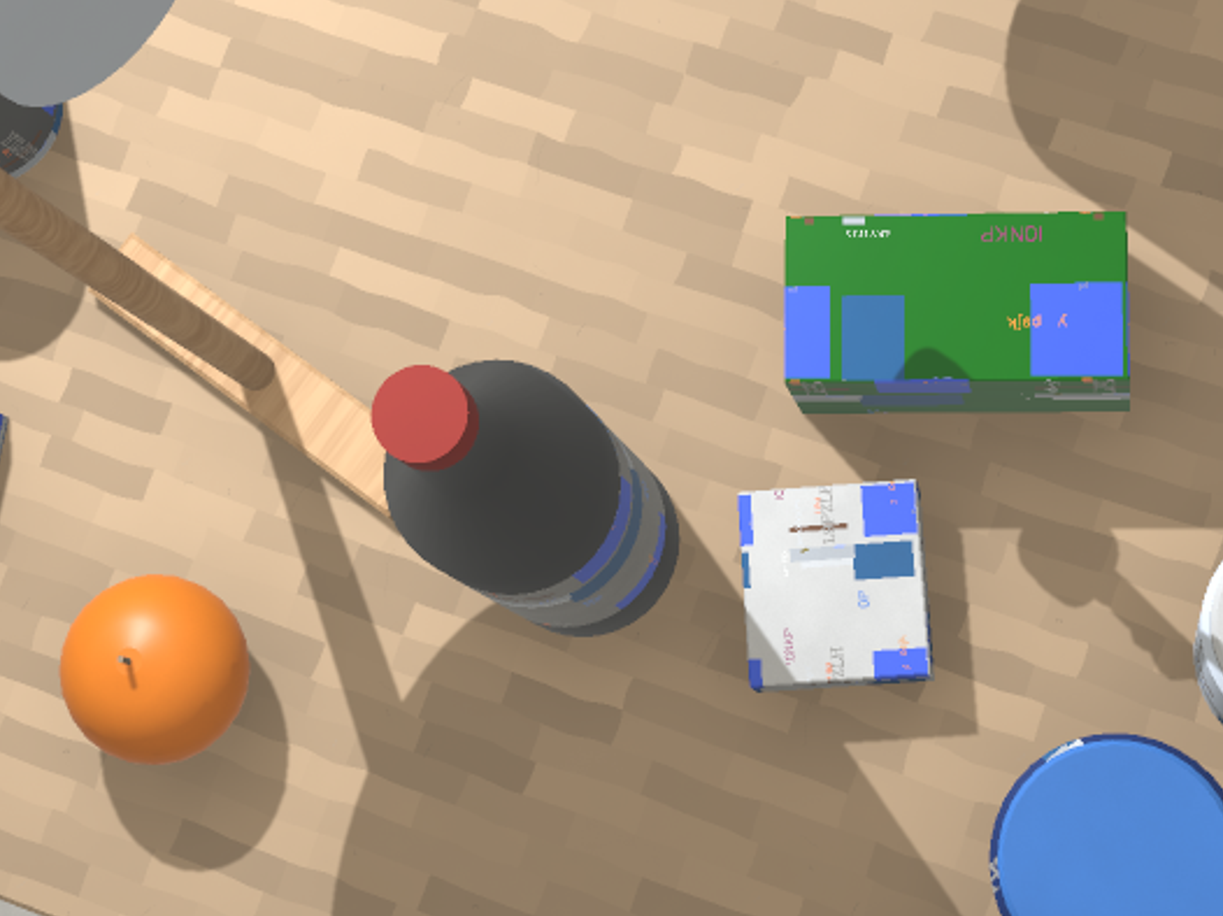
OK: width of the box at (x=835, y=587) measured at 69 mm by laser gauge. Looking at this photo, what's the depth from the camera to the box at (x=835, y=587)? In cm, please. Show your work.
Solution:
Physical span = 6.9 cm (given)
Edges: (745, 592), (926, 579)
Span in the image = √((926 − 745)² + (592 − 579)²) = 181 px
Focal length ≈ 3120 px
Depth = focal length × physical span / span in the image = 3120 × 6.9 / 181 = 118.9 cm
